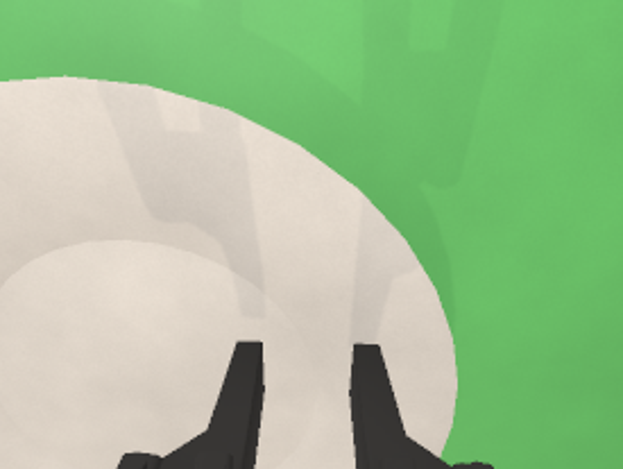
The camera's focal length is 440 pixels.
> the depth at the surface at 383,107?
112 millimeters
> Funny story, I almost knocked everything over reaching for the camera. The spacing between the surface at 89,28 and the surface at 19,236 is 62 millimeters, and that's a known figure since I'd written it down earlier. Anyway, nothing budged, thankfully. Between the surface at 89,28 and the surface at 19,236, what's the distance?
62 millimeters
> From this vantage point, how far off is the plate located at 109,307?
143 millimeters
